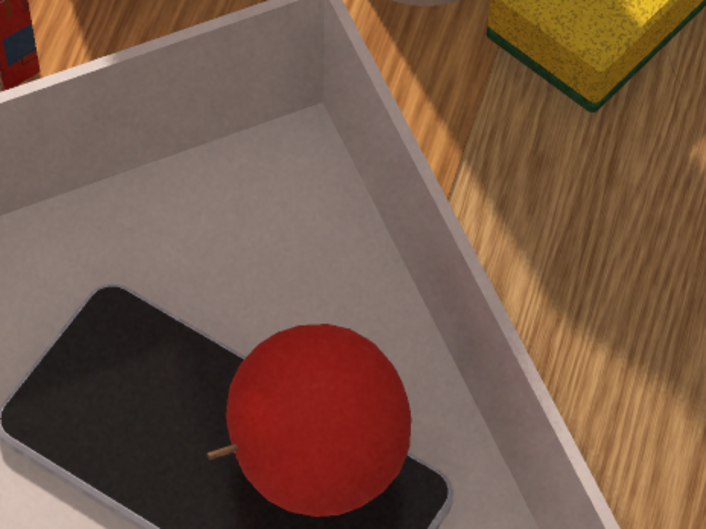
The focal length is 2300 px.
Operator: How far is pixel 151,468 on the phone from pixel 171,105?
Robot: 139 mm
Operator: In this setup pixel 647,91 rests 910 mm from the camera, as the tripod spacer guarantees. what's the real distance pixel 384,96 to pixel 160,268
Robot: 113 mm
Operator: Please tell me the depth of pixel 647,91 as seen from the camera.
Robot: 910 mm
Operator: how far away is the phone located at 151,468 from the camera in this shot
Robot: 811 mm
